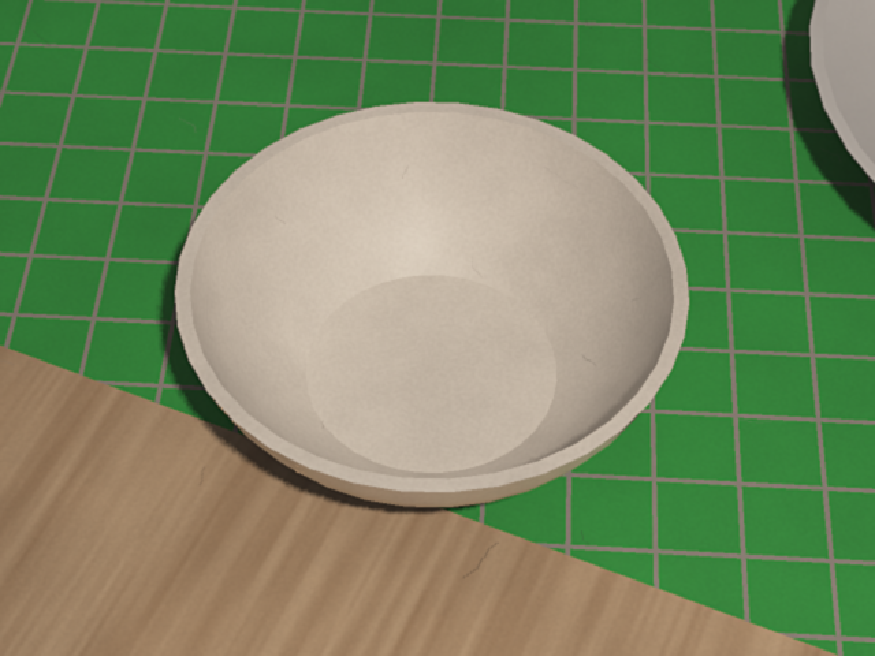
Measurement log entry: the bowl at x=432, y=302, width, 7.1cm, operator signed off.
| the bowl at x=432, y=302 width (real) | 7.1cm |
